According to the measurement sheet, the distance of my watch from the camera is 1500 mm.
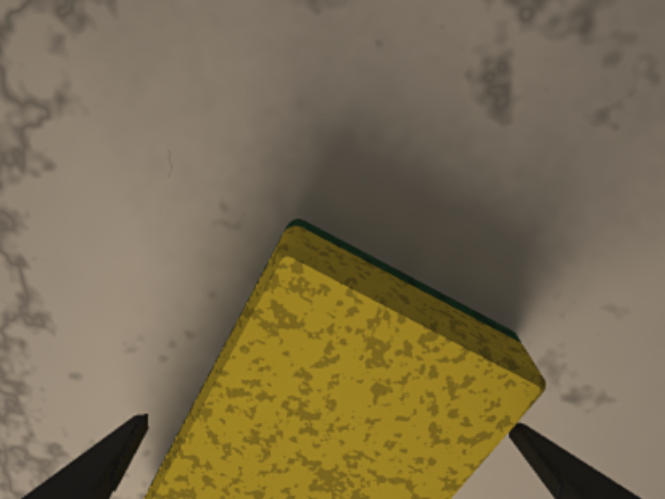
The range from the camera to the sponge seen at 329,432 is 129 mm.
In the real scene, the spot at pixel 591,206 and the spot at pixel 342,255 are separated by 63 mm, point to point.
